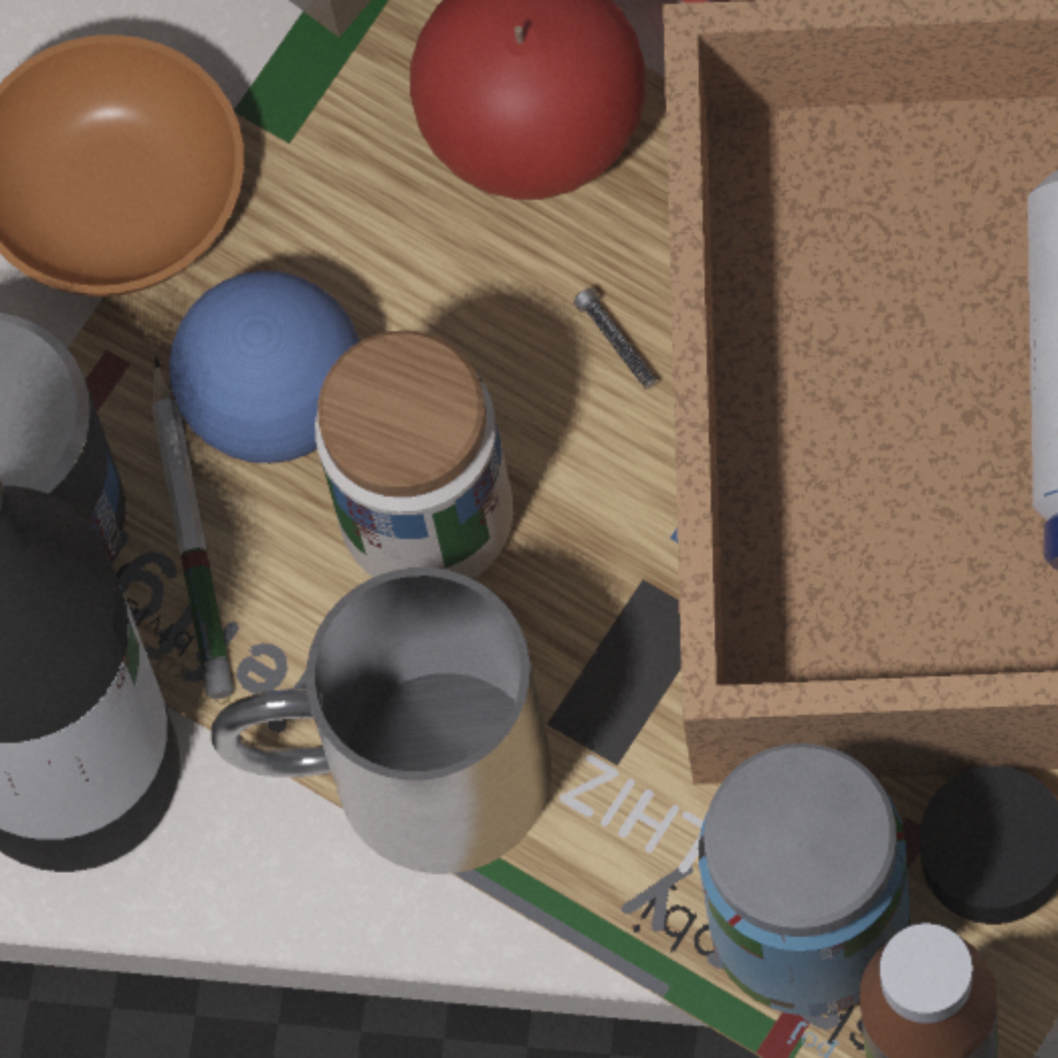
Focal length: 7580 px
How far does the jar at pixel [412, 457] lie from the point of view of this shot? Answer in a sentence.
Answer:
Seen from the camera, the jar at pixel [412, 457] lies at a depth of 2.53 metres.
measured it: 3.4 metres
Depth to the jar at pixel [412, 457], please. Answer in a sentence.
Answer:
The range from the camera to the jar at pixel [412, 457] is 3.4 metres.
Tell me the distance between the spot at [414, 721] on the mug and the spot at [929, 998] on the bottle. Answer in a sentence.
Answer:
The vector from the spot at [414, 721] on the mug to the spot at [929, 998] on the bottle has a length of 0.33 metres.
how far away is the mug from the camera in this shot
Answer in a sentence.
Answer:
The mug has a depth from the camera of 3.51 metres.
